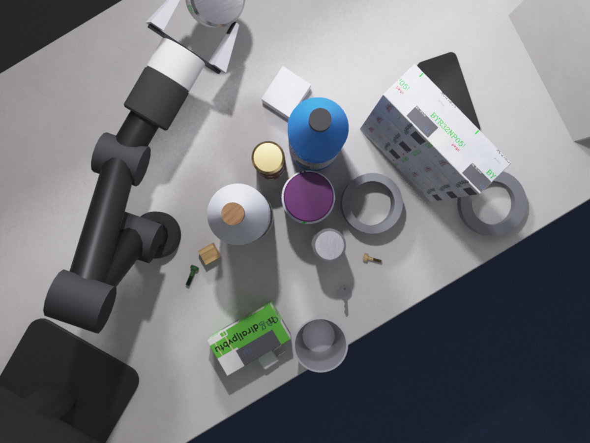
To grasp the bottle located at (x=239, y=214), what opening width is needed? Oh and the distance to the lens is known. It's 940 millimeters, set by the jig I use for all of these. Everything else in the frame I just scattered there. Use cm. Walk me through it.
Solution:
Distance ≈ 94.0 cm (your figure)
Opposite edges: (216, 192), (261, 237)
Span in pixels = sqrt((261 - 216)^2 + (237 - 192)^2) = 64 px
Focal length ≈ 660 px
Actual span = distance * span in pixels / focal length = 94.0 * 64 / 660 = 9.1 cm
